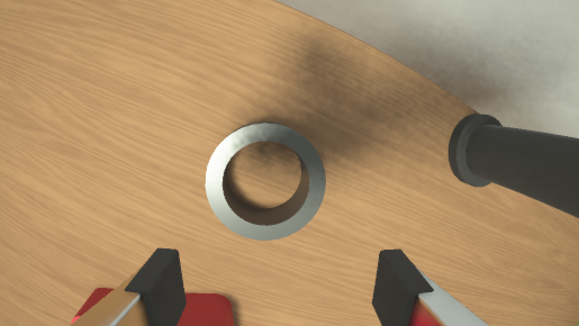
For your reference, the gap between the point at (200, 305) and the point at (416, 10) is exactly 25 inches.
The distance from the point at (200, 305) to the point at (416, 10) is 25 inches.
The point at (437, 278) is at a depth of 20 inches.
